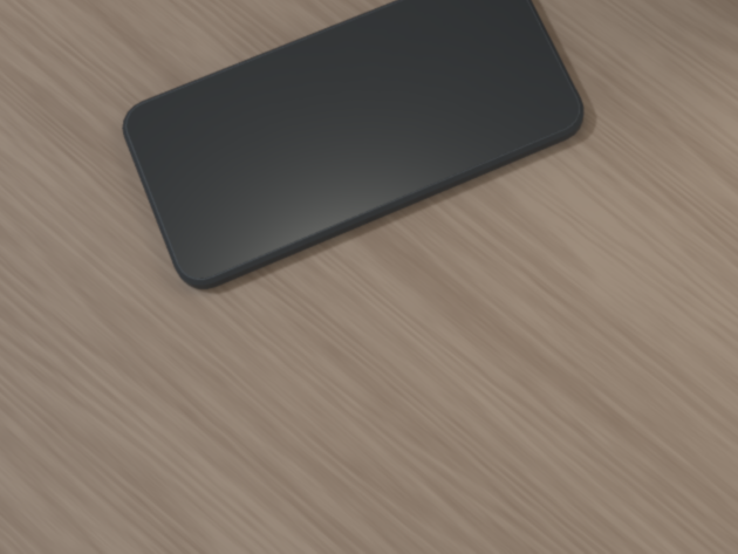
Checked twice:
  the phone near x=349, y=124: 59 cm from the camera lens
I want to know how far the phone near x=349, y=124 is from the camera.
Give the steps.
Depth = 59.0 cm (from the question)
Answer: 59.0 cm
